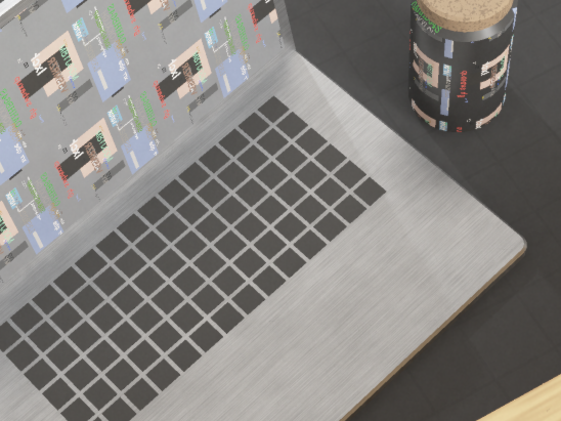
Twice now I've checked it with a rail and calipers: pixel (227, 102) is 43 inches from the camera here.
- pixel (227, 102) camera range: 43 inches
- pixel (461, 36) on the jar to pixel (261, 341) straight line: 9.2 inches
